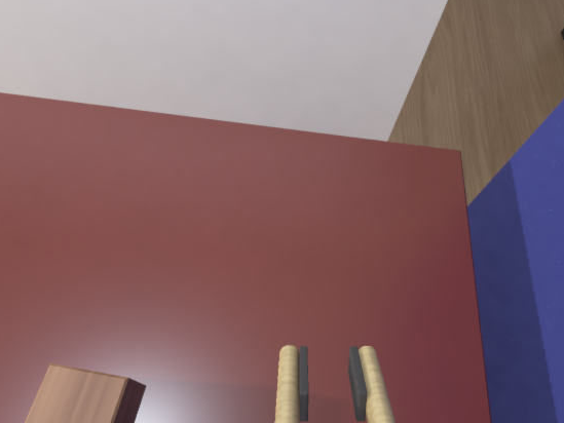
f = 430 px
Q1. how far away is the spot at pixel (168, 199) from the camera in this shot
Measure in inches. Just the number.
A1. 12.8

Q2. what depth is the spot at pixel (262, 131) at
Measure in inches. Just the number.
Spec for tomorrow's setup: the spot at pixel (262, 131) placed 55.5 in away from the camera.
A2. 14.1

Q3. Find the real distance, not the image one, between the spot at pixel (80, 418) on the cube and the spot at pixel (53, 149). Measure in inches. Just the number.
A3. 8.2

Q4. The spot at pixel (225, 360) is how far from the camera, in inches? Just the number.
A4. 10.8

